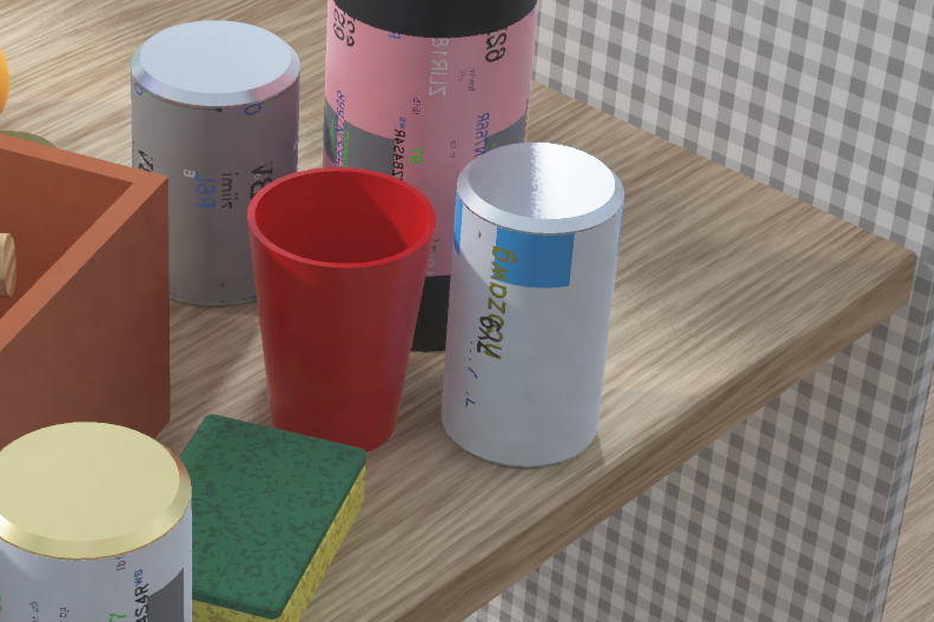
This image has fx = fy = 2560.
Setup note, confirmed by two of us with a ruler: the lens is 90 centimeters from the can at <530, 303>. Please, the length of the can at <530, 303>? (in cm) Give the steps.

Depth: about 90.0 cm (from the question)
Opposite edges: (520, 467), (543, 143)
Size in pixels = sqrt((543 - 520)^2 + (467 - 143)^2) = 325 px
True size = depth * size in pixels / focal length = 90.0 * 325 / 2560 = 11.4 cm
